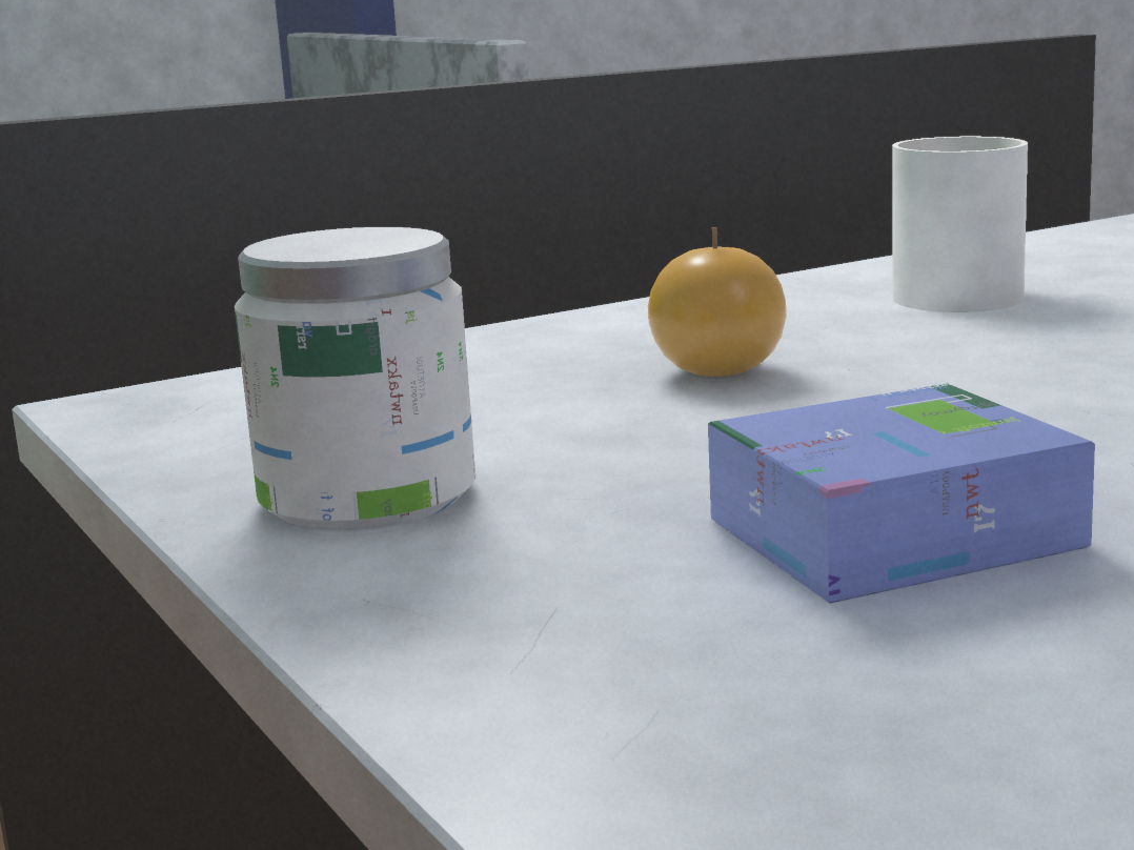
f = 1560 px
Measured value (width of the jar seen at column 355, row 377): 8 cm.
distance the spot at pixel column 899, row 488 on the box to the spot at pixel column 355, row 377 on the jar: 19.5 cm
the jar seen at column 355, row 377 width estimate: 8 cm
